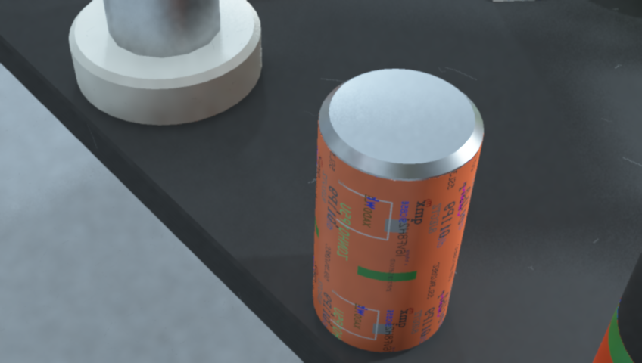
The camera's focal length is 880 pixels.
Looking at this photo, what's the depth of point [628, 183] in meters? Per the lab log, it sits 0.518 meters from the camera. 0.518 meters
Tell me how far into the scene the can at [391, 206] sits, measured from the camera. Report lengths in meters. ~0.351 meters
